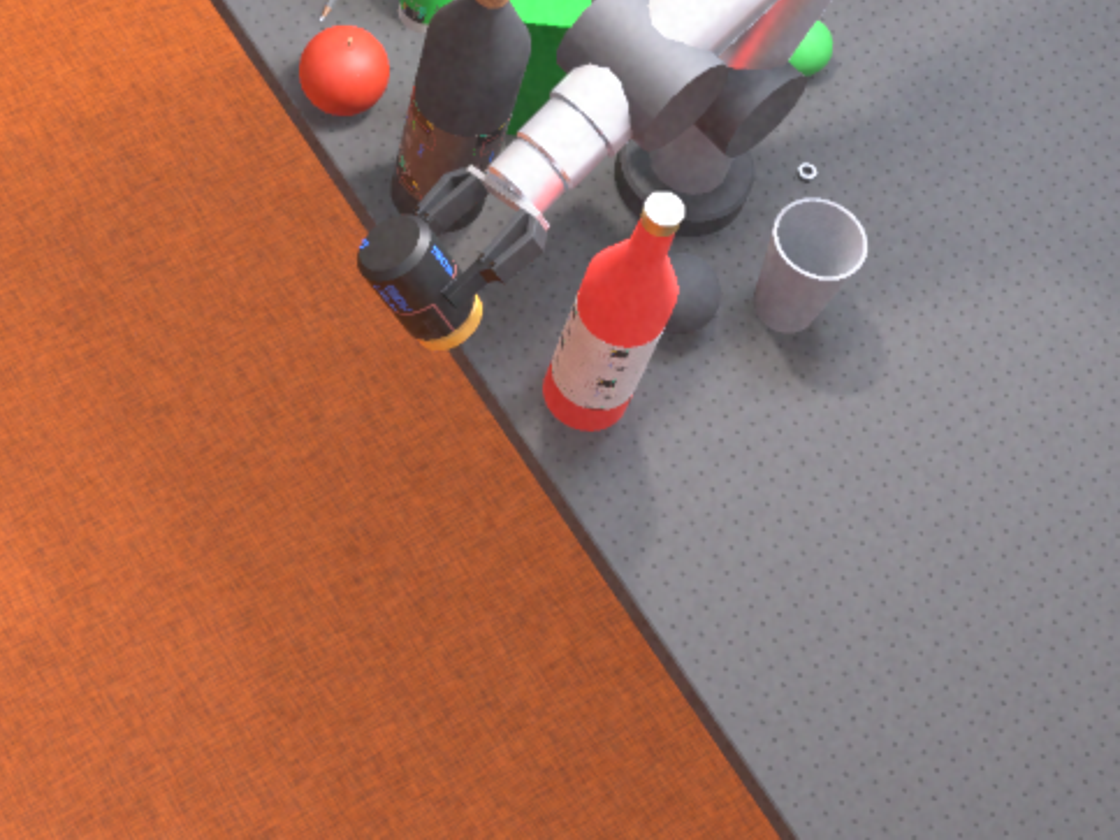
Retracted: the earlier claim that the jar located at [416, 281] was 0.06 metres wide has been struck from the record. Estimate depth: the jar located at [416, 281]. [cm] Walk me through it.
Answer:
True size ≈ 6.2 cm
Opposite edges: (389, 306), (452, 259)
Size in pixels = √((452 - 389)² + (306 - 259)²) = 79 px
Focal length ≈ 2290 px
Distance = focal length · true size / size in pixels = 2290 · 6.2 / 79 = 179.7 cm
